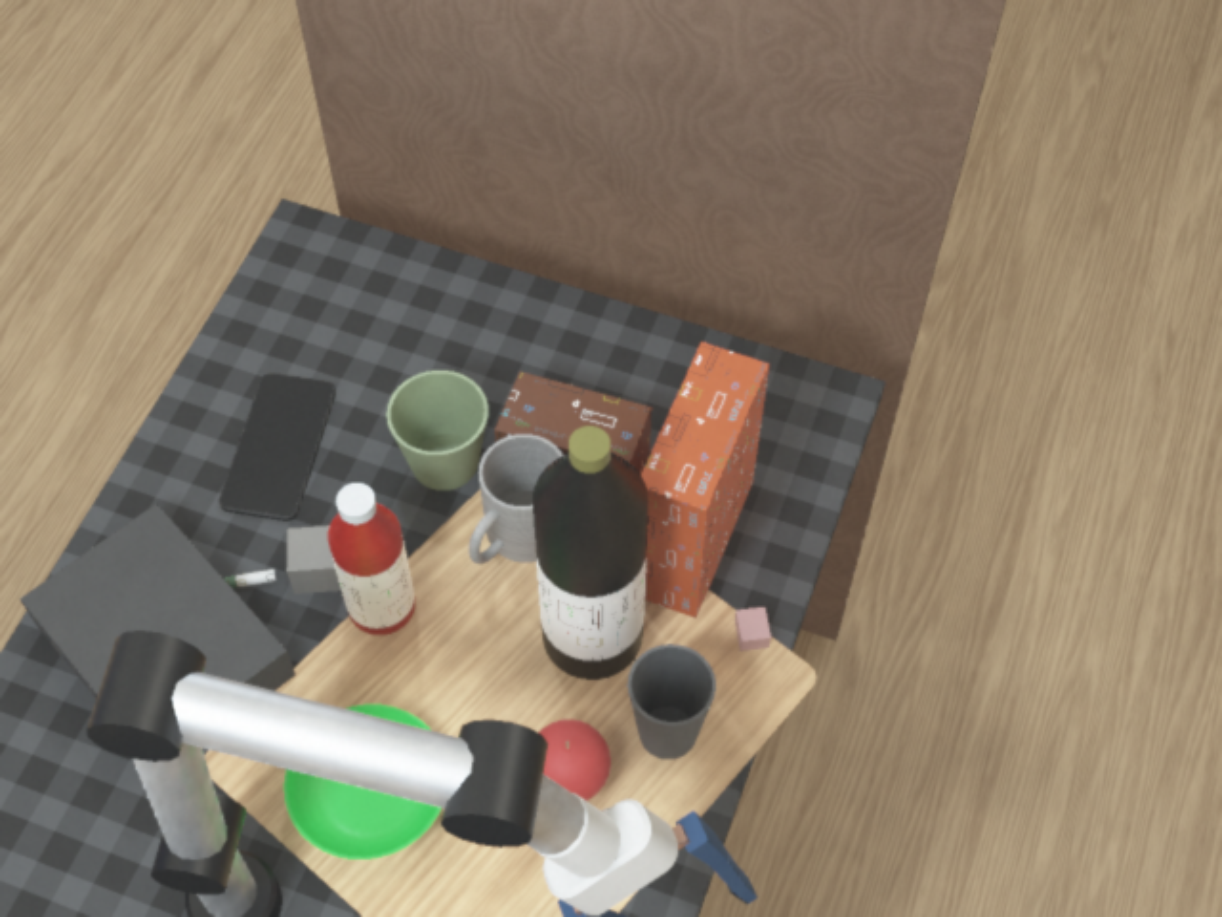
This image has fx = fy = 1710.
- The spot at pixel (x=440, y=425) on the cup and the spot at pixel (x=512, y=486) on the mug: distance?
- 0.1 metres
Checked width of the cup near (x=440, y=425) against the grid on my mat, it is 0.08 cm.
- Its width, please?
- That 0.08 cm doesn't fit this picture. I'd estimate 0.08 metres.
